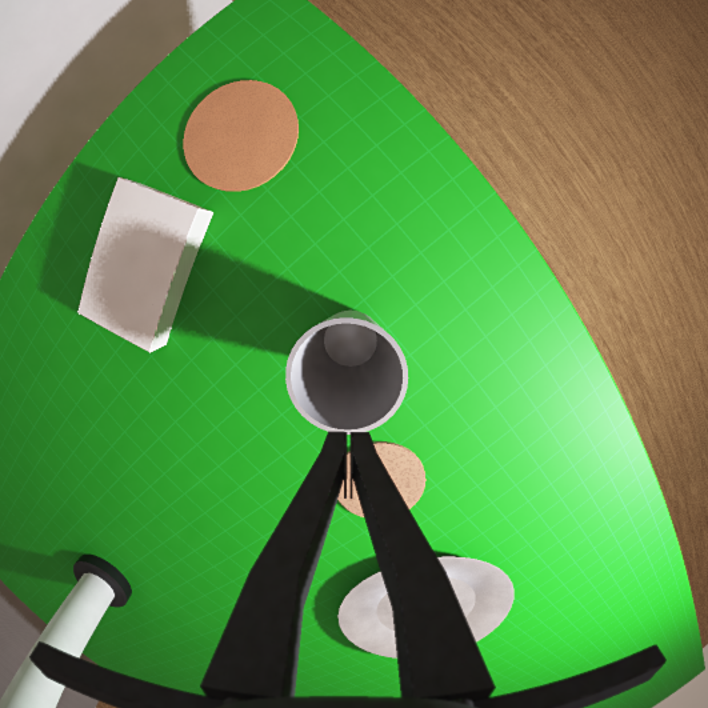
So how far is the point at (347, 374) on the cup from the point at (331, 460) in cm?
16.6 cm

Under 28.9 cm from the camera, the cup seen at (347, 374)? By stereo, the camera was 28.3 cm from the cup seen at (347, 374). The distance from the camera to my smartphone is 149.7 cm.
yes

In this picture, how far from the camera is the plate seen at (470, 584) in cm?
35.8 cm

